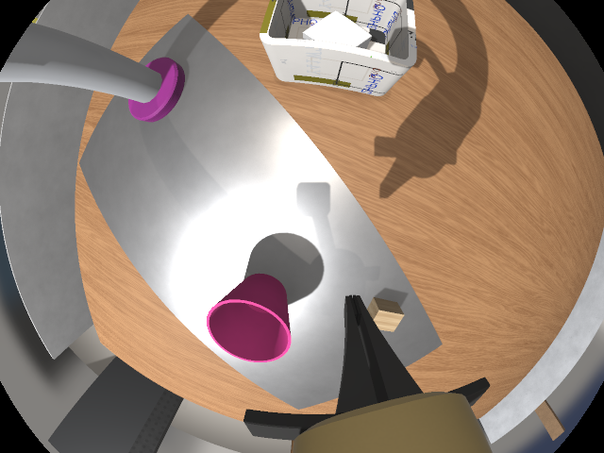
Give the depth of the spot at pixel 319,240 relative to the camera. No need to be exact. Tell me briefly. The camera is separated from the spot at pixel 319,240 by 0.23 m.
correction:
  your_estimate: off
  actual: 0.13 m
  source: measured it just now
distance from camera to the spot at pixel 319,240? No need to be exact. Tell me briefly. Along the camera's viewing axis, the spot at pixel 319,240 is 0.13 m out.
